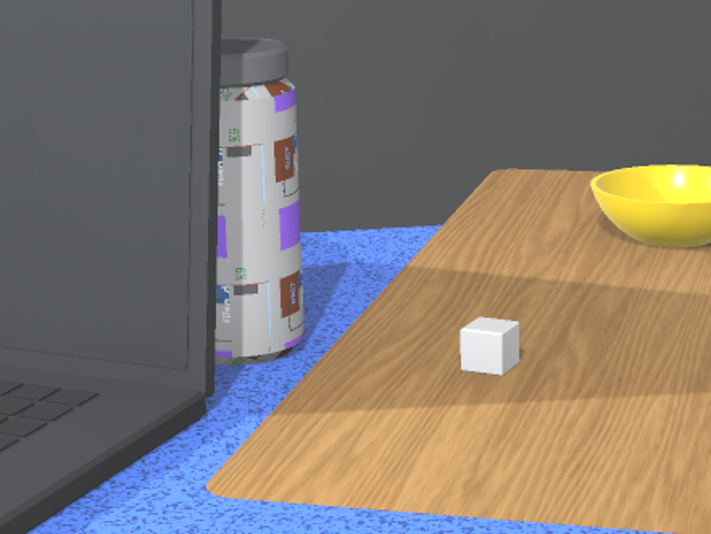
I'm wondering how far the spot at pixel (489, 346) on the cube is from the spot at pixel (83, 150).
19.9 cm.
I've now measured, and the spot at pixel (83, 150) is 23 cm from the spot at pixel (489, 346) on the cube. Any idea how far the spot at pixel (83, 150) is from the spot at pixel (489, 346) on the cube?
23 cm.
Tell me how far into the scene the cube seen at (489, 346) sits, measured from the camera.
95.9 cm.
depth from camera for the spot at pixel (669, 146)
166.4 cm.
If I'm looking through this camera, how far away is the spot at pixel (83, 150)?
92.5 cm.
